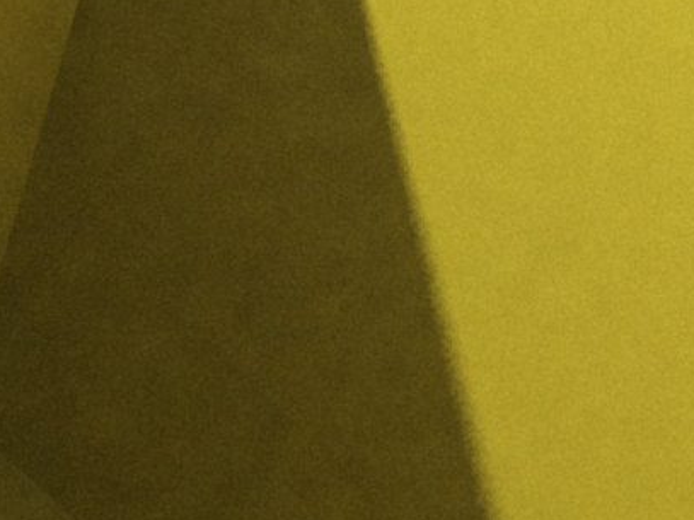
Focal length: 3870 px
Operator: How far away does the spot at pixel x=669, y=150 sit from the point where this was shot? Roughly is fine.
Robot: Roughly 47 centimeters.
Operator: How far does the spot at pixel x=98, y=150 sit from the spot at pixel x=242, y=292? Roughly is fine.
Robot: Roughly 3 centimeters.
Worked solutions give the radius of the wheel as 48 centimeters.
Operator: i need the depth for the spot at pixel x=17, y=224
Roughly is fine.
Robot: Roughly 56 centimeters.
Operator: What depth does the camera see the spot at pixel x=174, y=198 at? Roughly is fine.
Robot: Roughly 53 centimeters.
